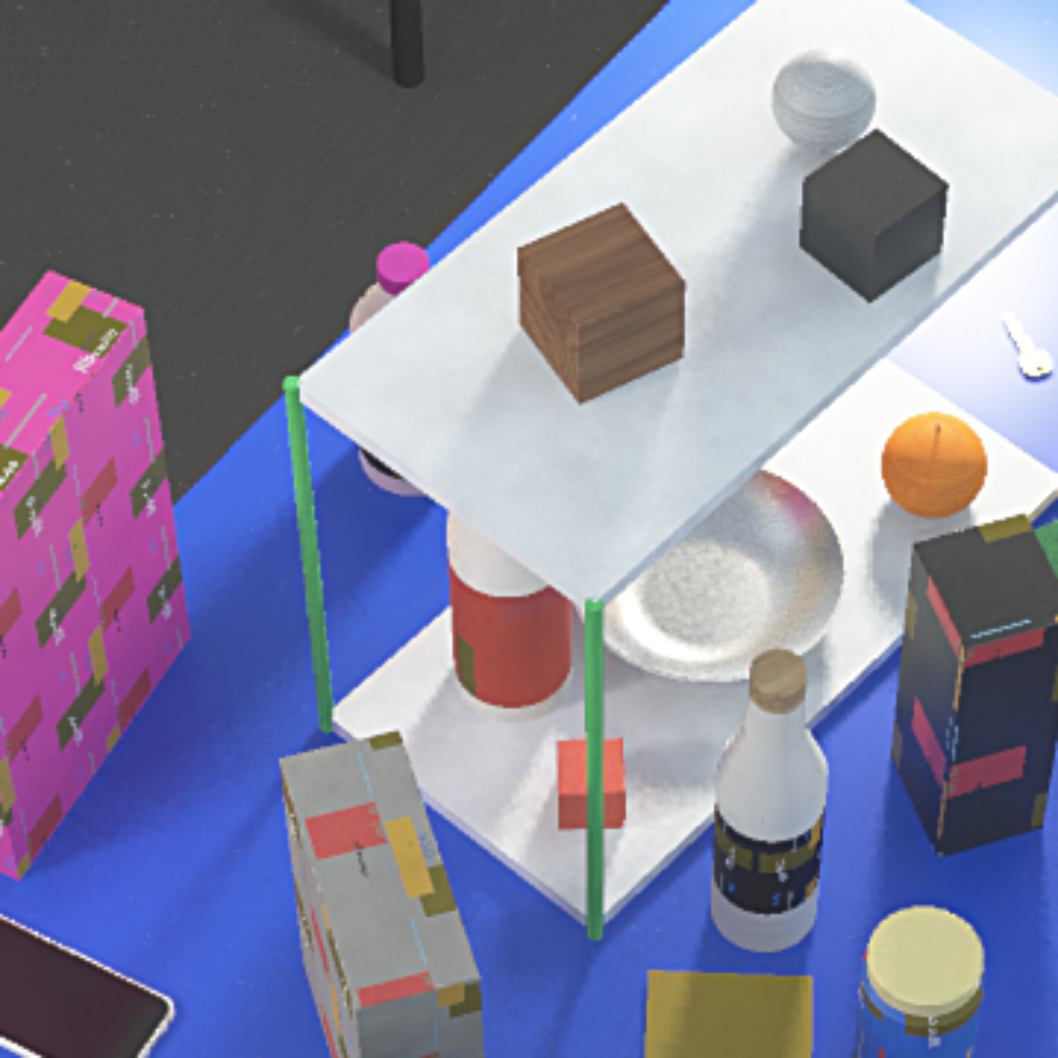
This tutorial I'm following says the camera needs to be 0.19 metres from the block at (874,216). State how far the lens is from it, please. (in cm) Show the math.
True span: about 7.9 cm
Opposite edges: (818, 171), (931, 261)
Span in the image = sqrt((931 - 818)^2 + (261 - 171)^2) = 144 px
Focal length: about 4000 px
Distance = focal length * true span / span in the image = 4000 * 7.9 / 144 = 219.4 cm
